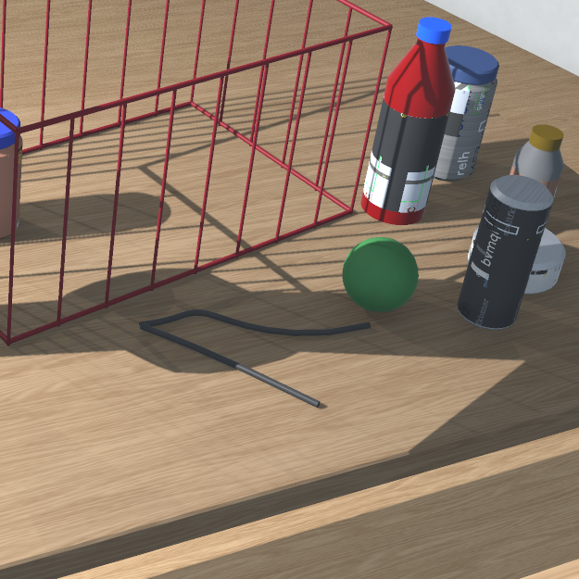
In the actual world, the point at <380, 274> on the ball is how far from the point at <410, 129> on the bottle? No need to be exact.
Just about 7 in.

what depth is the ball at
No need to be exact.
Approximately 45 in.

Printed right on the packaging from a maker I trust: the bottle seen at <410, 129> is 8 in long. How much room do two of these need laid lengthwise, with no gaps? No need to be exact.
That would be 16 in.

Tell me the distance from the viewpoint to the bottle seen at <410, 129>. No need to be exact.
48 in from the camera.

